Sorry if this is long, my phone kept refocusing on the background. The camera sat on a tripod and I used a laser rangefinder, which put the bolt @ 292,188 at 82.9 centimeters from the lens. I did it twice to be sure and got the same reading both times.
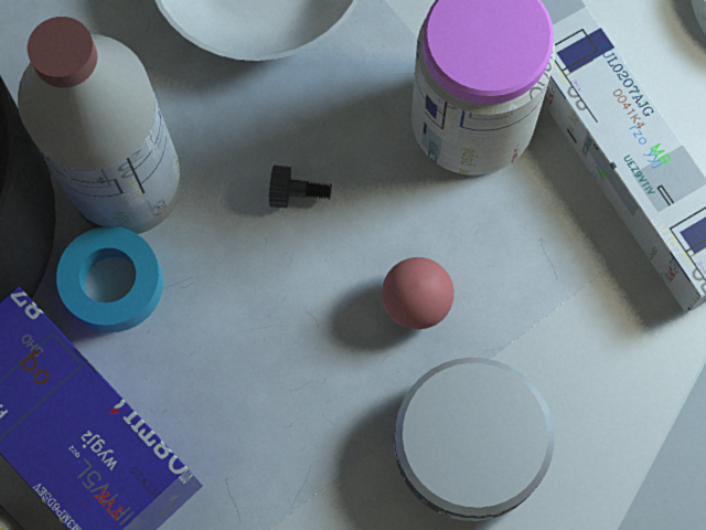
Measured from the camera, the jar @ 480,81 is 73.3 centimeters away.
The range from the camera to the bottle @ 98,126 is 70 centimeters.
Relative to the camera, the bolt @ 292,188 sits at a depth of 82.9 centimeters.
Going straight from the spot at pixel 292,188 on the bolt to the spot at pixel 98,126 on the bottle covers 15.8 centimeters.
